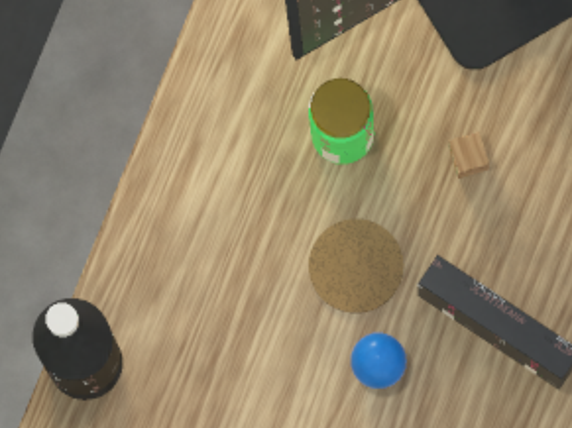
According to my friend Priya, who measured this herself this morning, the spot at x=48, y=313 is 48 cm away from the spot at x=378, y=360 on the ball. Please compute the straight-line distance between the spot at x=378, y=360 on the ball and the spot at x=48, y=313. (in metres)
0.48 m

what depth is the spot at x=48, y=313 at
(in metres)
4.9 m

